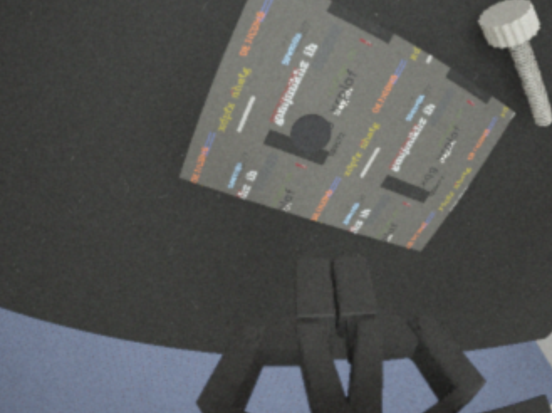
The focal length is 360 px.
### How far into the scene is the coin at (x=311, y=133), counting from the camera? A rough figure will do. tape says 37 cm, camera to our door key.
Somewhere near 20 cm.

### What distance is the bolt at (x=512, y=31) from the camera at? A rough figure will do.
I'd estimate 16 cm.

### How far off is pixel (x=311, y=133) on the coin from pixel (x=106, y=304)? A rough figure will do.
Close to 26 cm.

